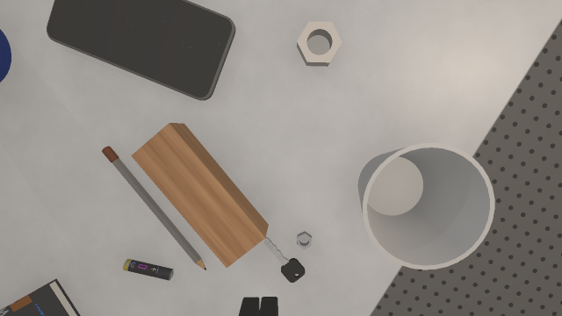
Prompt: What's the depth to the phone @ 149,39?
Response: 26.6 centimetres

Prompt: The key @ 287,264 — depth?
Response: 28.7 centimetres

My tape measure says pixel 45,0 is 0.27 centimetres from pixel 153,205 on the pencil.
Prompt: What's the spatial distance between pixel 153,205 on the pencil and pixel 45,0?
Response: I think there's been a mix-up: it looks like 20.5 centimetres, not 0.27 centimetres.

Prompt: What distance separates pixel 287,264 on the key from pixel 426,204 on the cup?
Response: 13.3 centimetres

